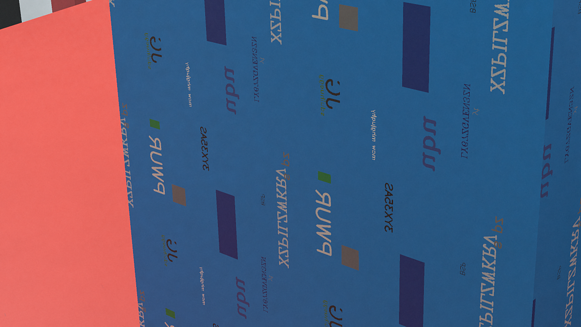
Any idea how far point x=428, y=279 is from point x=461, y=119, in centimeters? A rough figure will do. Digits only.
5
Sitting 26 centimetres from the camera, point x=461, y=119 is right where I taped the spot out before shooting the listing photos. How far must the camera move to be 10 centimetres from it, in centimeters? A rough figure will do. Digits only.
16
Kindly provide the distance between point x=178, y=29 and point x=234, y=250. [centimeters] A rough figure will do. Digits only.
7
